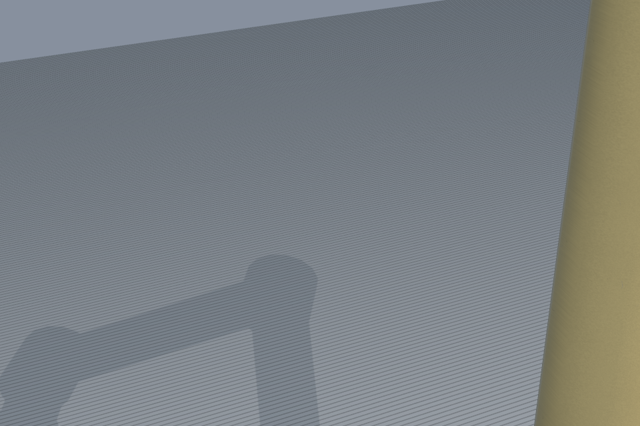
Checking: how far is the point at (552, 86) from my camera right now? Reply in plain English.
The point at (552, 86) has a depth from the camera of 415 cm.
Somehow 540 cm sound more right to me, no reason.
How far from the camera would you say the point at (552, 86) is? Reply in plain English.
The point at (552, 86) sits 415 cm from the camera.
